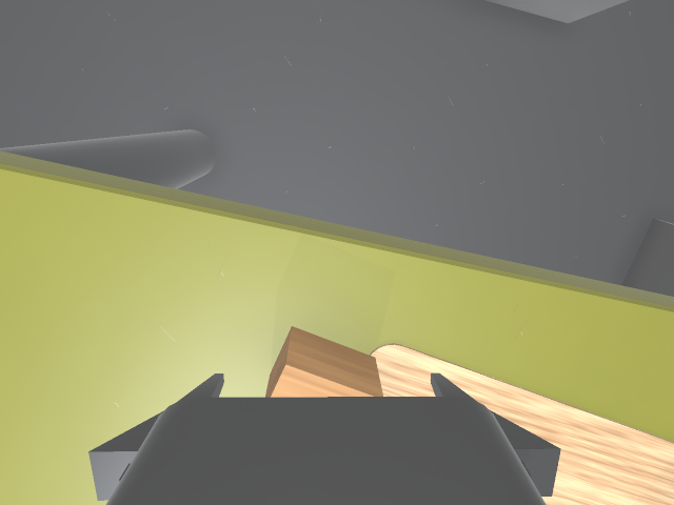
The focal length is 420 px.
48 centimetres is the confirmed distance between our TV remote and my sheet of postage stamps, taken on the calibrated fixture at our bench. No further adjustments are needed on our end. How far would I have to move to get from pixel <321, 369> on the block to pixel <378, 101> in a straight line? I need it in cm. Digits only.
67.6

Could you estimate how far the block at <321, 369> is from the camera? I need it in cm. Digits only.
19.2

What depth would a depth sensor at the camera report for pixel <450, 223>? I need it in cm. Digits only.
85

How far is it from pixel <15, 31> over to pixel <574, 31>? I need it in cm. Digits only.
98.2

